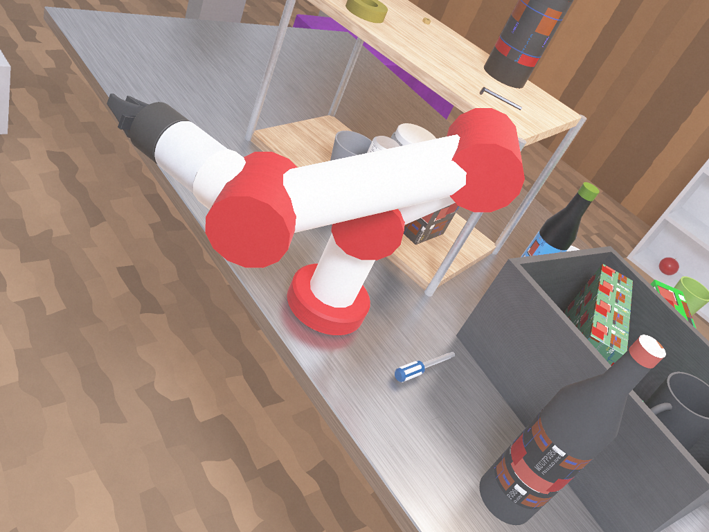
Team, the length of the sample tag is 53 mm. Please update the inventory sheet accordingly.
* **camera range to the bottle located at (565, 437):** 714 mm
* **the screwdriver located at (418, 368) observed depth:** 929 mm
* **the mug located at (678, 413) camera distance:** 848 mm
